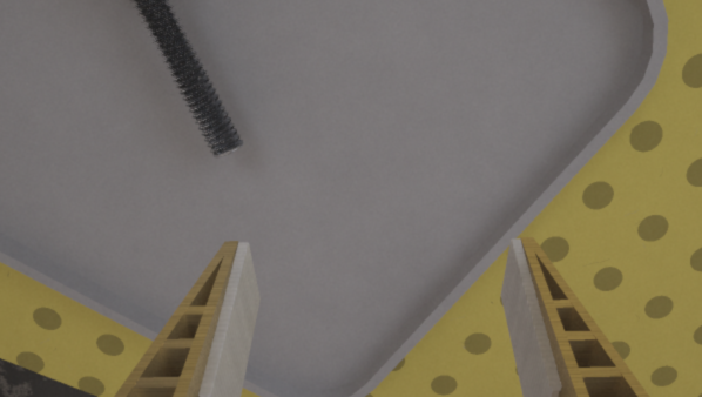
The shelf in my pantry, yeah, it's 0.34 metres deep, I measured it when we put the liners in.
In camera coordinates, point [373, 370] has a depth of 0.261 metres.
